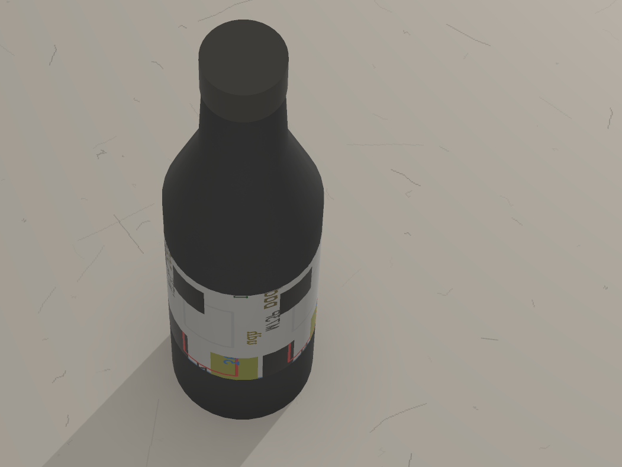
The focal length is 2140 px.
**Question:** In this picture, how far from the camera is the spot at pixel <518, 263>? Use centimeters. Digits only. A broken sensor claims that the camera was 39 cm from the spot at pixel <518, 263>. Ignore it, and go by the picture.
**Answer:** 93.7

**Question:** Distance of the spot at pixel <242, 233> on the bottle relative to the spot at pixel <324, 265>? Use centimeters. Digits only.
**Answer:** 17.1

